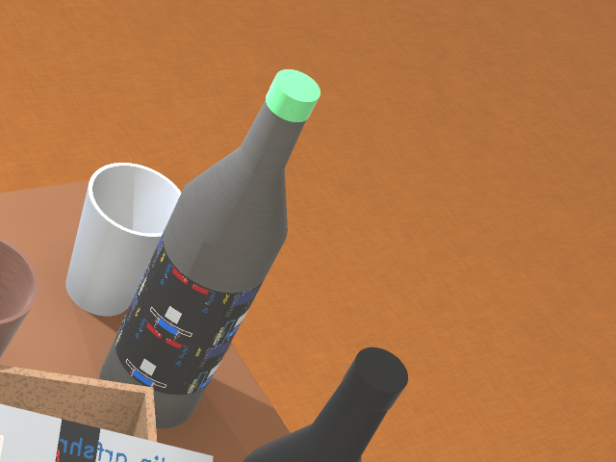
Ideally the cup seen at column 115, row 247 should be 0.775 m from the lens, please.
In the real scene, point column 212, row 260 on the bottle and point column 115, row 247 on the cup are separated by 0.136 m, point to point.
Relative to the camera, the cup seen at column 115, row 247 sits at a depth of 1.09 m.
